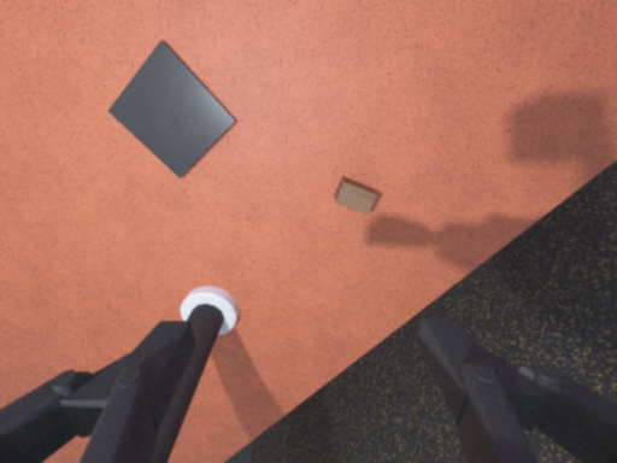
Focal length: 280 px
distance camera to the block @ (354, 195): 0.344 m.
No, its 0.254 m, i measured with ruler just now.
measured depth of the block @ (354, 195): 0.254 m.
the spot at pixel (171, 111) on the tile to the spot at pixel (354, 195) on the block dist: 0.176 m.
